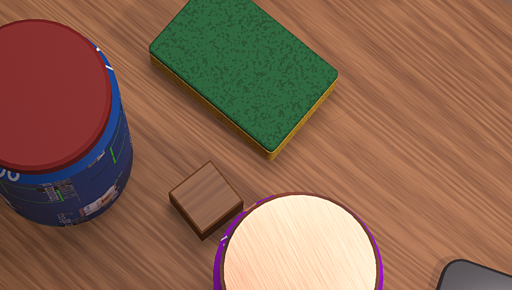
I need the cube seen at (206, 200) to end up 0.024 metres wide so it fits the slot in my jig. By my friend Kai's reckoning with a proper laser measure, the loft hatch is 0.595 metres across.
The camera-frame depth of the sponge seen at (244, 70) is 0.935 metres.
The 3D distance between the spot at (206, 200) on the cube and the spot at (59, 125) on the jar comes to 0.143 metres.
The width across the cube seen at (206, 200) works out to 0.032 metres.
